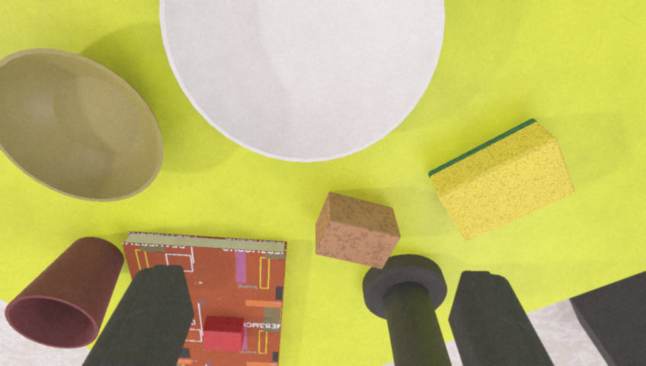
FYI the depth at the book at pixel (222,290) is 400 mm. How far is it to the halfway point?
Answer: 200 mm
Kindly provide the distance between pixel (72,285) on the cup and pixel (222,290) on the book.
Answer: around 136 mm
